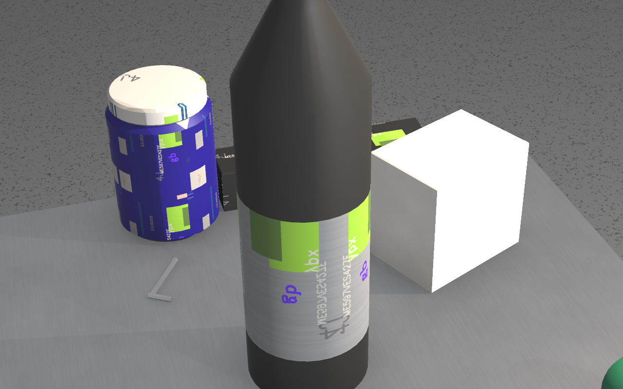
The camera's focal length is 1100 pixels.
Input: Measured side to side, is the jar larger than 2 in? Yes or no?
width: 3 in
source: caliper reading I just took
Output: yes
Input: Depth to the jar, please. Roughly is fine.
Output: roughly 31 in
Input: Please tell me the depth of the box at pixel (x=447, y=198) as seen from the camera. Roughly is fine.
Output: roughly 29 in
